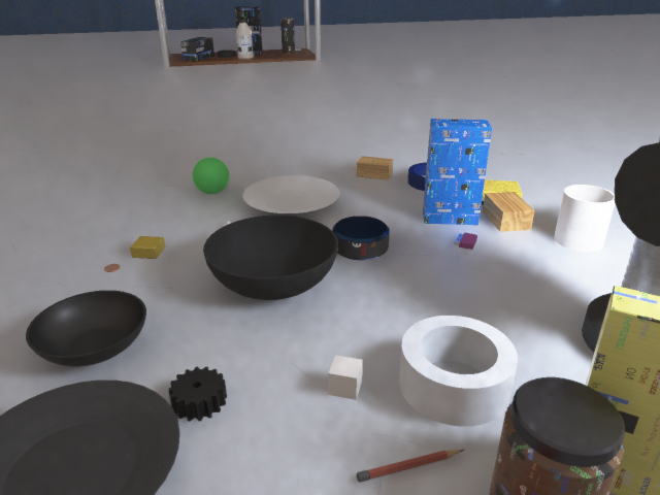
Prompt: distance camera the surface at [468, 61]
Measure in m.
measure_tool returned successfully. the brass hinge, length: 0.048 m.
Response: It's about 2.175 m away.

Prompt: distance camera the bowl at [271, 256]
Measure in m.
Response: It's roughly 0.79 m from the lens.

